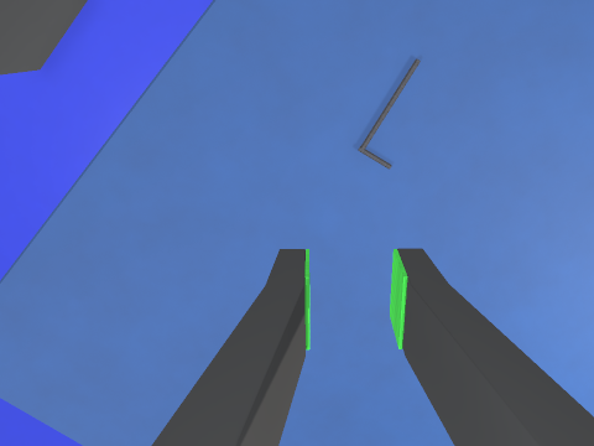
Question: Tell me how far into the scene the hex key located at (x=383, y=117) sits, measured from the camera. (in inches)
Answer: 16.1 in

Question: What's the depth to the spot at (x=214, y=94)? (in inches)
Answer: 16.1 in

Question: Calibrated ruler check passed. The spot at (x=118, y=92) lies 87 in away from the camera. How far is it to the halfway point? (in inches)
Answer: 43.5 in

